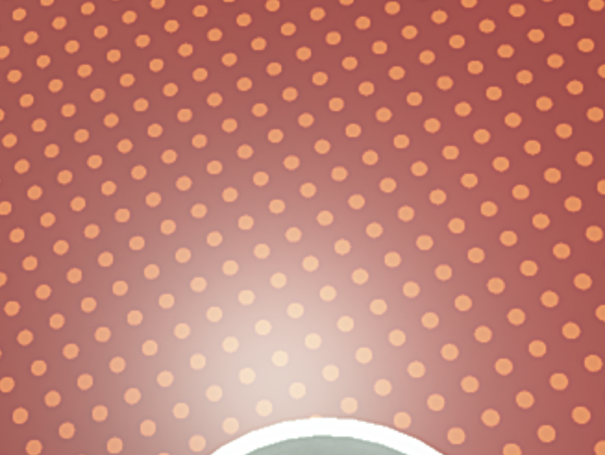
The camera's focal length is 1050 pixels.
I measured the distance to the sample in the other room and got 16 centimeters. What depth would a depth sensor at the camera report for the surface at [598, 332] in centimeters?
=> The depth at the surface at [598, 332] is 30.8 cm.
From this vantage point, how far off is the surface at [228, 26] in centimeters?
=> The depth of the surface at [228, 26] is 35.7 cm.
